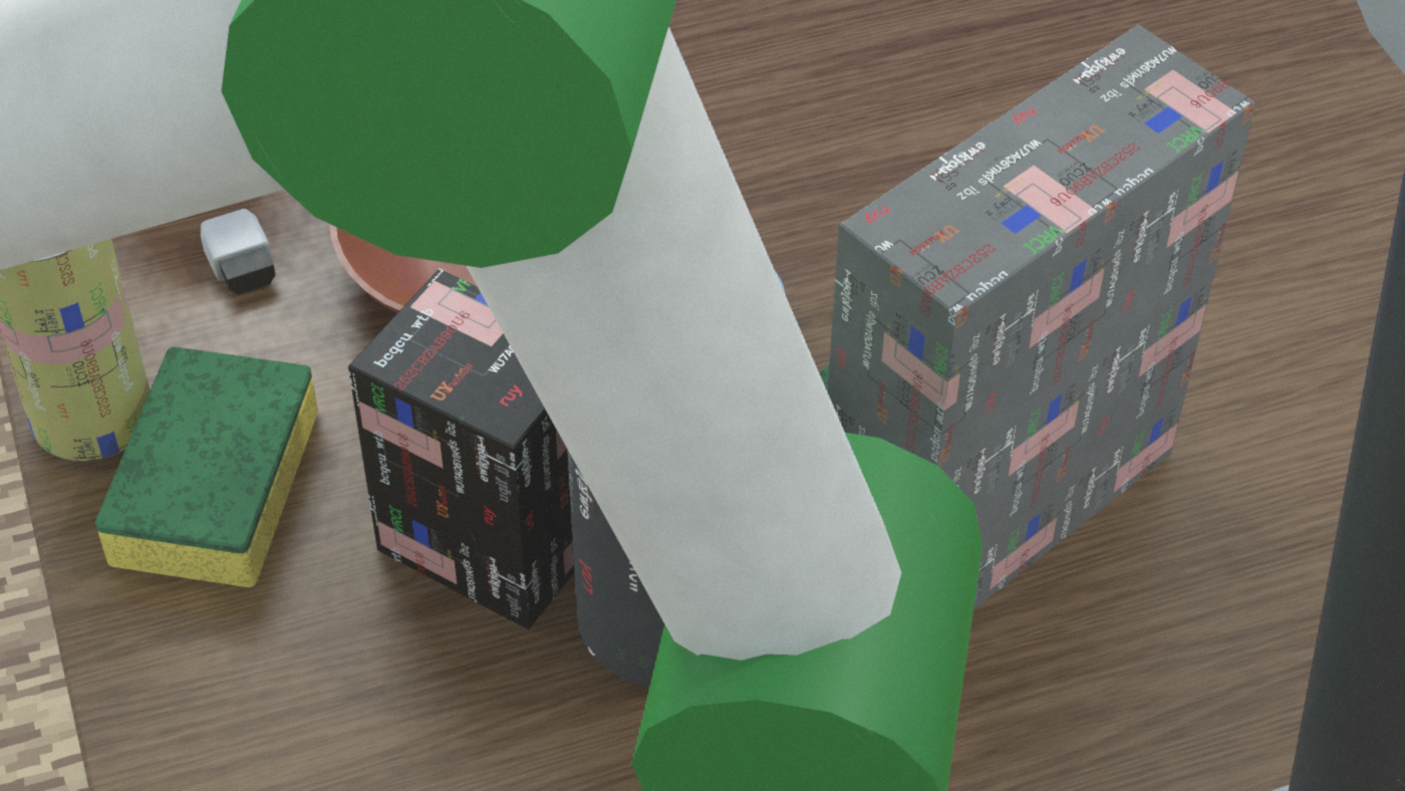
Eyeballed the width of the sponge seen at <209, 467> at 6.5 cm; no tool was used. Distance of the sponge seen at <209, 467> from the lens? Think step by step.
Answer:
Physical span ≈ 6.9 cm
Opposite edges: (130, 437), (287, 494)
Span in the image = √((287 − 130)² + (494 − 437)²) = 167 px
Focal length ≈ 2490 px
Distance = focal length × physical span / span in the image = 2490 × 6.9 / 167 = 102.9 cm
